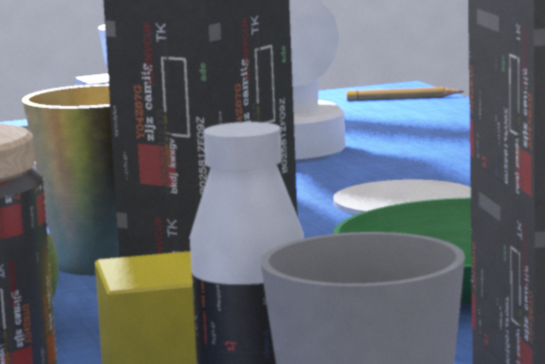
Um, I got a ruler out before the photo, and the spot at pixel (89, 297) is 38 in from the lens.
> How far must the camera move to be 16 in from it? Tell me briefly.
It works out to 22 in.
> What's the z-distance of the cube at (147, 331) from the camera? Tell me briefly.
30 in from the camera.
